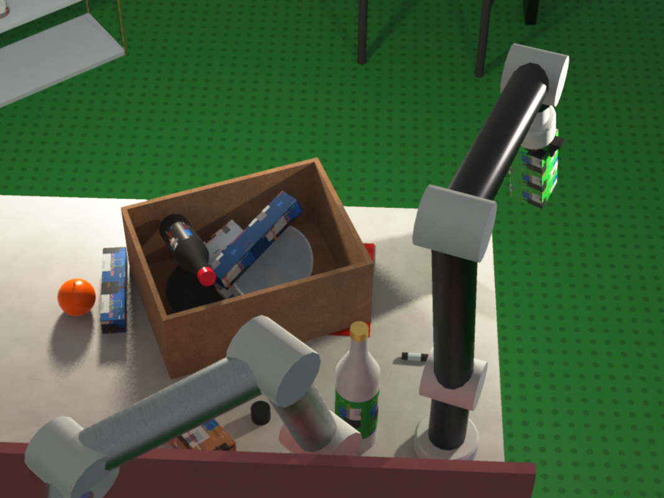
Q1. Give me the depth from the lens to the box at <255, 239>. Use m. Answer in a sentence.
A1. The box at <255, 239> has a depth from the camera of 2.52 m.

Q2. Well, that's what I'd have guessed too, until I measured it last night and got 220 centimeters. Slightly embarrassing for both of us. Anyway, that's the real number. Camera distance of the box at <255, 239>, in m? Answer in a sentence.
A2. In camera coordinates, the box at <255, 239> has a depth of 2.2 m.

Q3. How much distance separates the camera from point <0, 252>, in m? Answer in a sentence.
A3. The distance from the camera to point <0, 252> is 2.39 m.

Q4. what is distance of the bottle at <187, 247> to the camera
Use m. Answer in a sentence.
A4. The bottle at <187, 247> is at a depth of 2.19 m.

